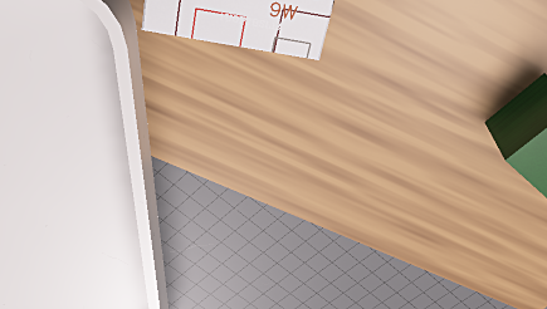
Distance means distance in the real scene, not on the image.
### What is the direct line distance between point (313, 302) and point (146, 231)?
4.7 inches

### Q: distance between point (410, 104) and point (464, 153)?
1.6 inches

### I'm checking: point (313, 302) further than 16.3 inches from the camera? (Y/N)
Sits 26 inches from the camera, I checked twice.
Y

